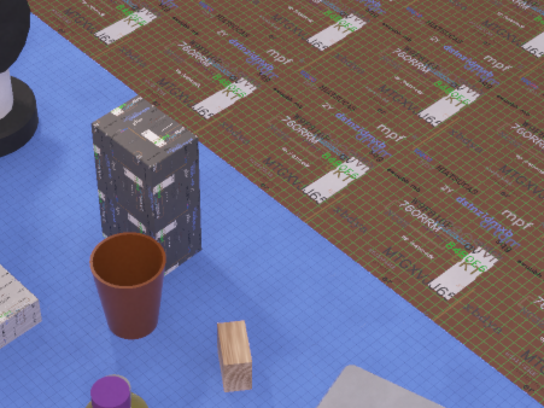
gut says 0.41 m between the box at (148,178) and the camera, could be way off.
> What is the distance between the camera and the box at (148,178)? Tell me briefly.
The camera is 1.35 m from the box at (148,178).
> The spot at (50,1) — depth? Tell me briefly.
Somewhere near 3.01 m.
